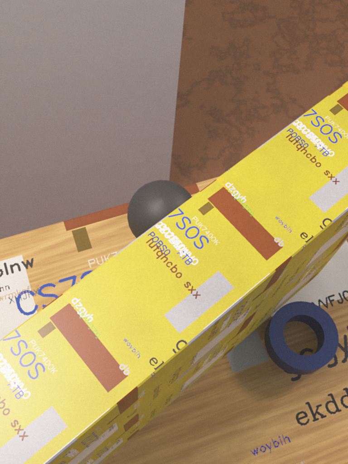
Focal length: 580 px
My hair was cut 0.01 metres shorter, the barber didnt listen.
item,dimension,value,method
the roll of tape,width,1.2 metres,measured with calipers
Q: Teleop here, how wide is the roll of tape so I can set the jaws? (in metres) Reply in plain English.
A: It looks closer to 0.053 metres, so I'd double-check that 1.2 metres.
